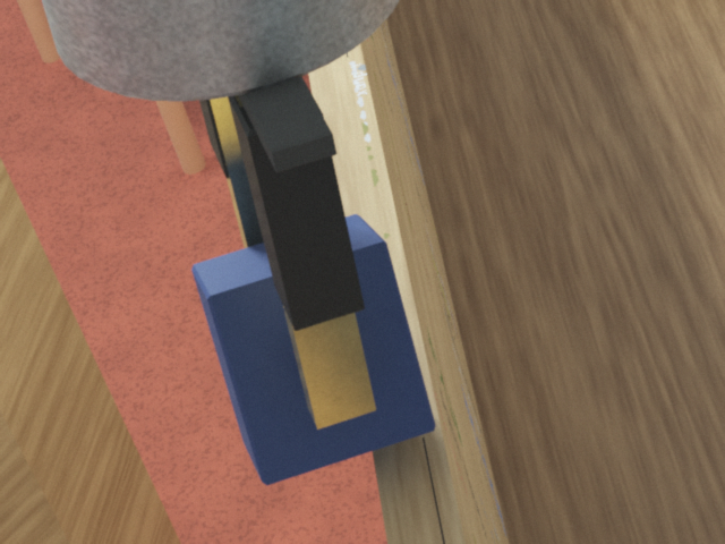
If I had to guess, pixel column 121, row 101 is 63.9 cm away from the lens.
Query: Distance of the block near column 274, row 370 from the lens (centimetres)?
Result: That's 50.8 cm.
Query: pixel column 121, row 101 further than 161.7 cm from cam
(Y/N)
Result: Y.
